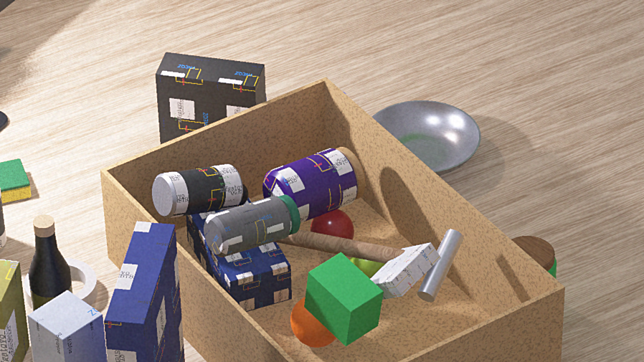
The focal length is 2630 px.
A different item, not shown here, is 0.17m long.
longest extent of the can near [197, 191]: 0.13m
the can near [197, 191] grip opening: 0.06m
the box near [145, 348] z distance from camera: 3.47m
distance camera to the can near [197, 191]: 3.85m
